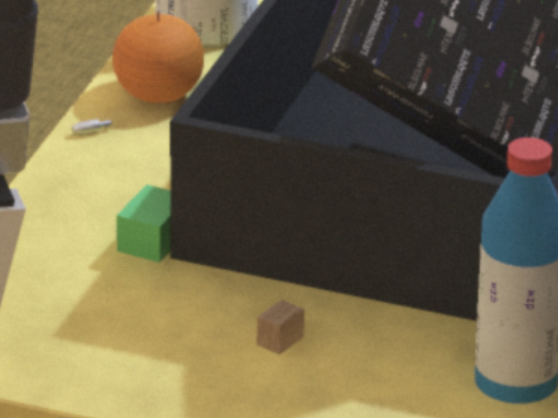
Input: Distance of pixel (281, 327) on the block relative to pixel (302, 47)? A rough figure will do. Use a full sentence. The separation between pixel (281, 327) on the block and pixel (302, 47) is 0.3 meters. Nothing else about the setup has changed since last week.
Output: A string stretched from pixel (281, 327) on the block to pixel (302, 47) would measure 0.3 meters.
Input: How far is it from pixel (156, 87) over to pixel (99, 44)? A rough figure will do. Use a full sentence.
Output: Measured point to point, pixel (156, 87) and pixel (99, 44) are 1.5 meters apart.
